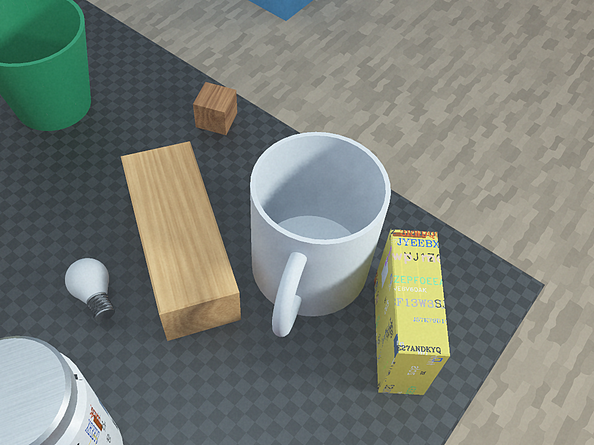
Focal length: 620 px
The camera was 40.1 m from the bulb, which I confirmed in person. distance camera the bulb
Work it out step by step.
40.1 m can't be right, so I'll go by the picture.
Physical size ≈ 2.3 cm
Edge pixels: (81, 300), (108, 275)
Size in the image = √((108 − 81)² + (300 − 275)²) = 37 px
Distance = focal length × physical size ÷ size in the image = 620 × 2.3 ÷ 37 = 38.5 cm
